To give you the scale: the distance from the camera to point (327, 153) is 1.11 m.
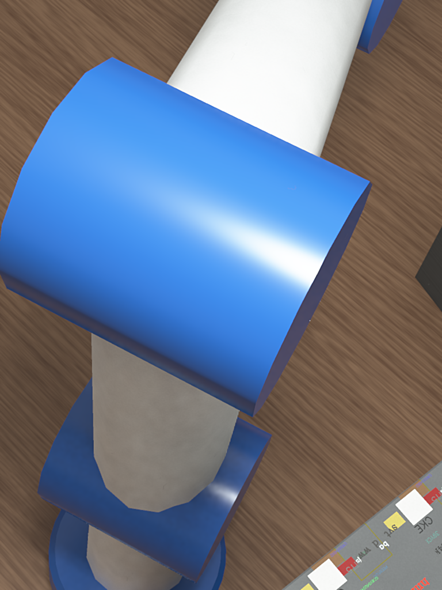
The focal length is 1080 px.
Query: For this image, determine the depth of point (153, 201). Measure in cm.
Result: 38.6
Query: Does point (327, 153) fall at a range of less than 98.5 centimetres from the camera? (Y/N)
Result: N
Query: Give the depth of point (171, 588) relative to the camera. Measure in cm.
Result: 81.3
